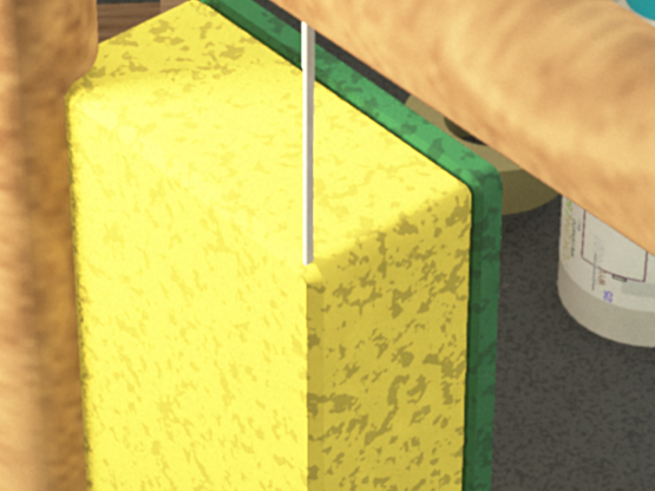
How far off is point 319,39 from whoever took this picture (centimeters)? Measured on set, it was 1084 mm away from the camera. 108.4 cm
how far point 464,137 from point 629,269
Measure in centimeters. Approx. 11 cm
